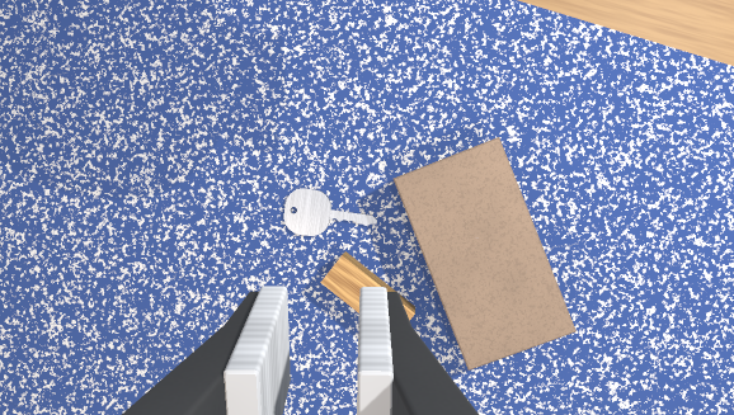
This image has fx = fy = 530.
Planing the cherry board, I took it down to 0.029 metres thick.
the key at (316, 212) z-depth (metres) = 0.31
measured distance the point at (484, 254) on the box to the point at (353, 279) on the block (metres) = 0.07
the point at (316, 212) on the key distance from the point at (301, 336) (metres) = 0.07
